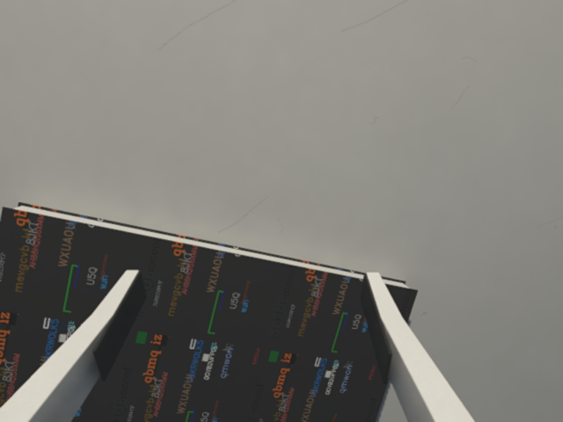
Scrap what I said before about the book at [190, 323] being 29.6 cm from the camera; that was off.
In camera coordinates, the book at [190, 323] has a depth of 21.3 cm.
